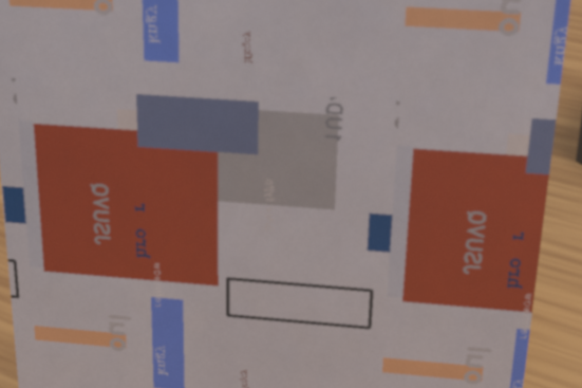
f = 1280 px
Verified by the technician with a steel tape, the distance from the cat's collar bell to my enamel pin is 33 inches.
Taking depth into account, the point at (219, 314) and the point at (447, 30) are 2.4 inches apart.
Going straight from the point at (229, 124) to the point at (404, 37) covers 1.2 inches.
